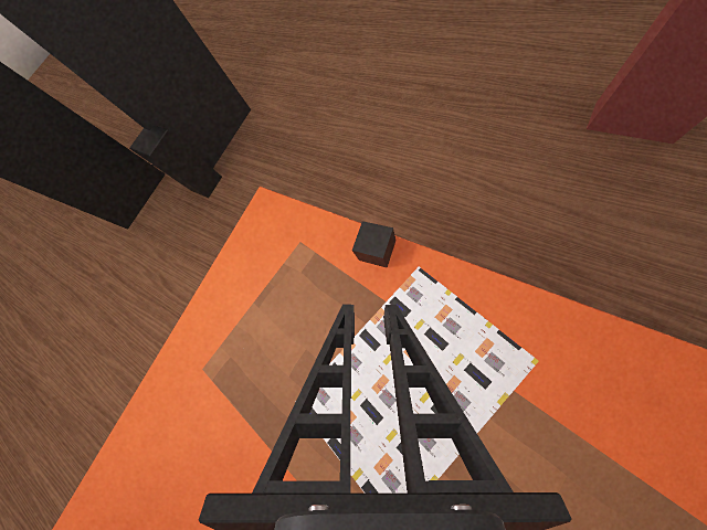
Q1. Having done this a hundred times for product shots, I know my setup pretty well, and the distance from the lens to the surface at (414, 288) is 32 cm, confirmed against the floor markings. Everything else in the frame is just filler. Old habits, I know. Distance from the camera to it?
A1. The camera is 32 cm from the surface at (414, 288).

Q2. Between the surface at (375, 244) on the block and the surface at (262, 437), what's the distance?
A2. 26.3 cm

